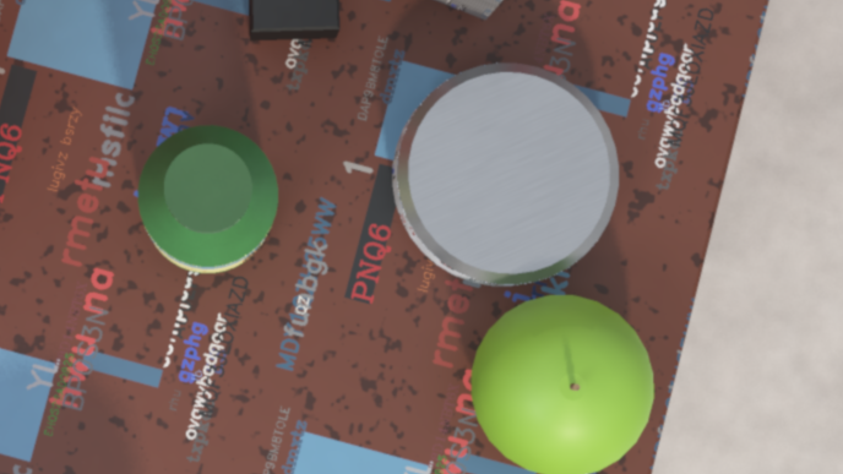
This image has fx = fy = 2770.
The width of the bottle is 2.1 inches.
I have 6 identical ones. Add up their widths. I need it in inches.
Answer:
12.6 inches.
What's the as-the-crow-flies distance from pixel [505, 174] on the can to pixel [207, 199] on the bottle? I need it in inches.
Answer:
7 inches.
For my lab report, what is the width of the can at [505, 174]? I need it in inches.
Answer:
3.7 inches.
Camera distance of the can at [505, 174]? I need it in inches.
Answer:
45 inches.
